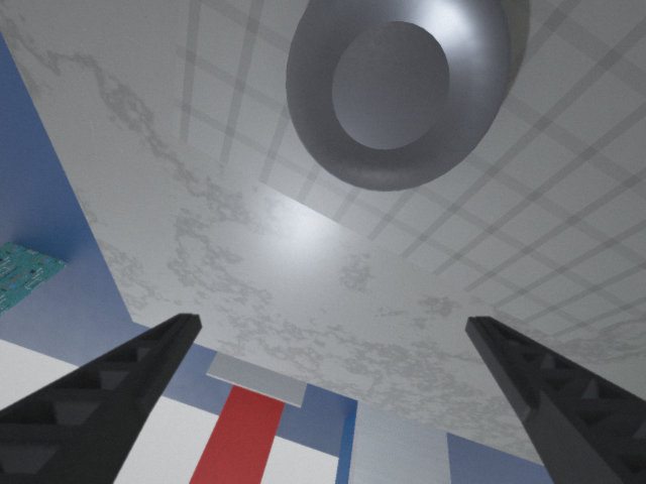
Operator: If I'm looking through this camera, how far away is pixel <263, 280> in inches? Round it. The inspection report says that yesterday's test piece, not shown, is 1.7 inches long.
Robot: 17
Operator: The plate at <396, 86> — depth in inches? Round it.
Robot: 9
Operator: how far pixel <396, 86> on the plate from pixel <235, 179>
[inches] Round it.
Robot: 8
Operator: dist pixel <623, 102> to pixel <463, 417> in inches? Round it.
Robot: 25
